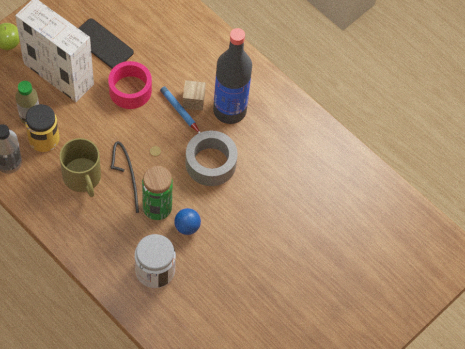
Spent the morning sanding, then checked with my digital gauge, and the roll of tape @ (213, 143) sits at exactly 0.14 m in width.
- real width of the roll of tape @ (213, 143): 0.14 m.
